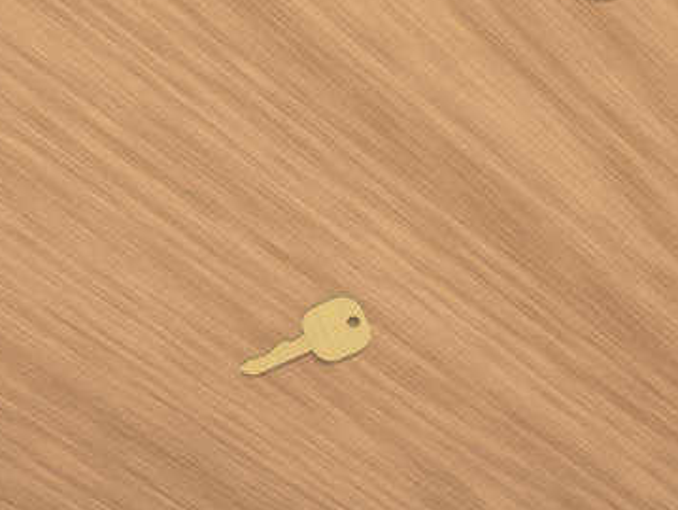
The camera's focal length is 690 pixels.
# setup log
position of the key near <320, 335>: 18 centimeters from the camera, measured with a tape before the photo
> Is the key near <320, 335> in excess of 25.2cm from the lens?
no
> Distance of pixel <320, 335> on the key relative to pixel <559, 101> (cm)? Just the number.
8.2
